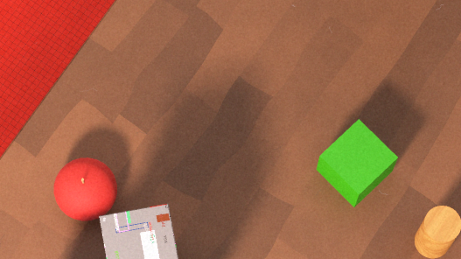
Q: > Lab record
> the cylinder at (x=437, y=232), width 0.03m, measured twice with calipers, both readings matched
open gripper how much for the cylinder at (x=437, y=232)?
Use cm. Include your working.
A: Actual span = 3.0 cm (given)
Answer: 3.0 cm
